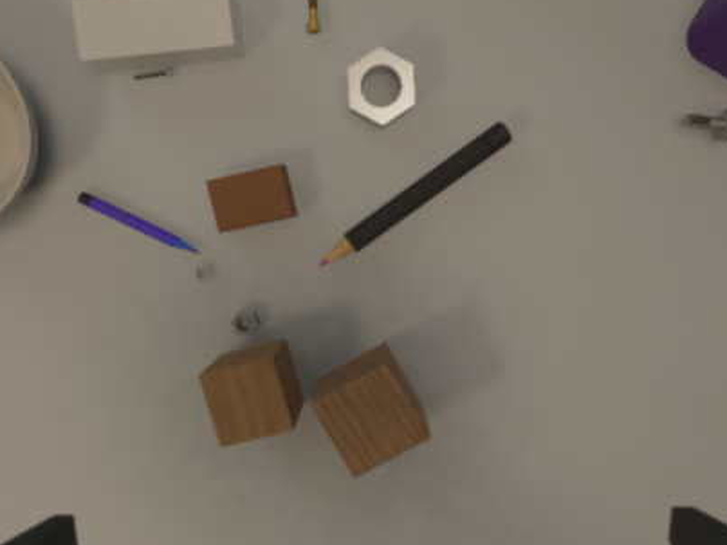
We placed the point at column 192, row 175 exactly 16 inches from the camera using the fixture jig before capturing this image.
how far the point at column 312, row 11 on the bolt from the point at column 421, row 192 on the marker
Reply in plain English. As the crow flies, the point at column 312, row 11 on the bolt to the point at column 421, row 192 on the marker is 6 inches.
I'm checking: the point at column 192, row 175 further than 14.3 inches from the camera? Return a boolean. True
